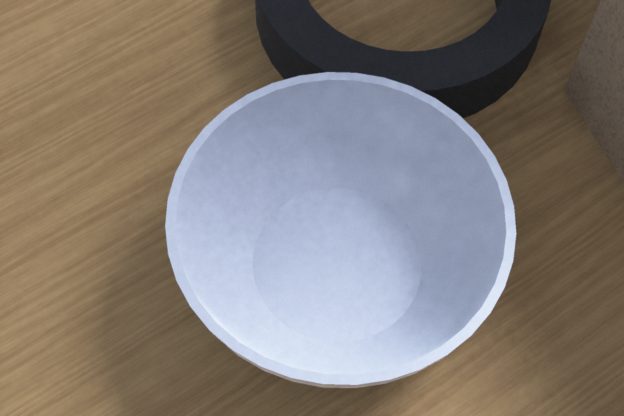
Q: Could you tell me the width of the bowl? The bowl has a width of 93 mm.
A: 93 mm
